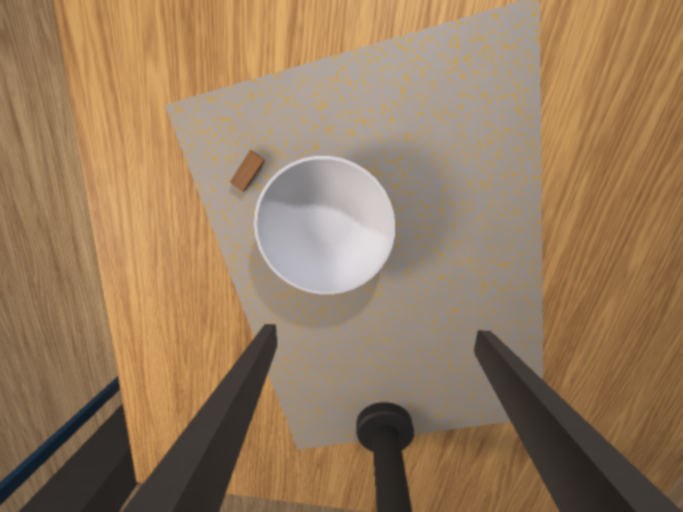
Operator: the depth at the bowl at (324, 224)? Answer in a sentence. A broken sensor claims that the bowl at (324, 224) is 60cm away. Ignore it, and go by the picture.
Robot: The distance from the camera to the bowl at (324, 224) is 34.1cm.
